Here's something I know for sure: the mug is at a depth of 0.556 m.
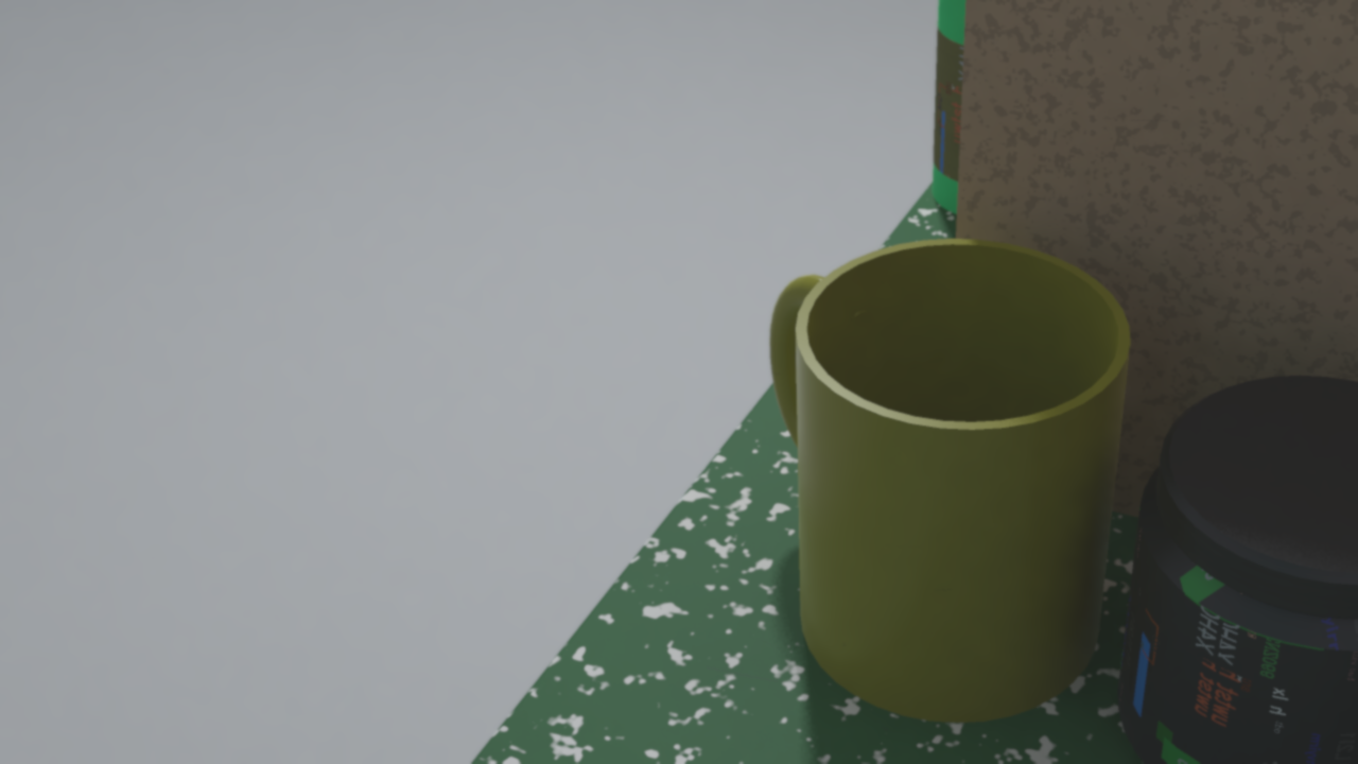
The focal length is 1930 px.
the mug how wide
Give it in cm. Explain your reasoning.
Depth ~ 55.6 cm (given)
Endpoints: (798, 463), (1113, 497)
Apparent span = sqrt((1113 - 798)**2 + (497 - 463)**2) = 317 px
Physical span = depth * apparent span / focal length = 55.6 * 317 / 1930 = 9.1 cm
